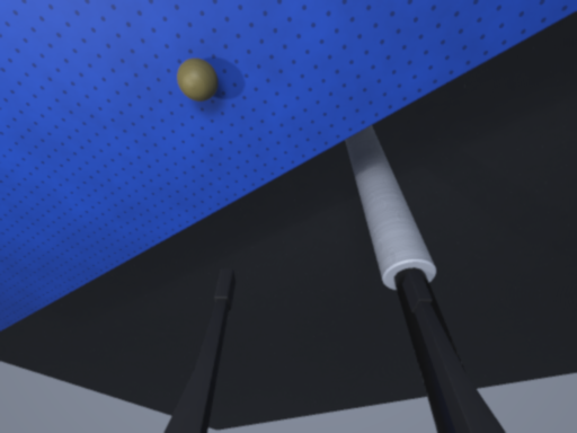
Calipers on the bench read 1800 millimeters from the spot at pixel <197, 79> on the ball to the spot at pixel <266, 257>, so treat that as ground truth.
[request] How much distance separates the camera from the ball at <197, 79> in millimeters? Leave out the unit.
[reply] 305
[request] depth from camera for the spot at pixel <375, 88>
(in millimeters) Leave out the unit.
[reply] 348
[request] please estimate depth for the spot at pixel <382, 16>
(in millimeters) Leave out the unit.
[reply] 300
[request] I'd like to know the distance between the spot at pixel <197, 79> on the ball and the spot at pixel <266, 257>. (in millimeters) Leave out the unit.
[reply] 1800
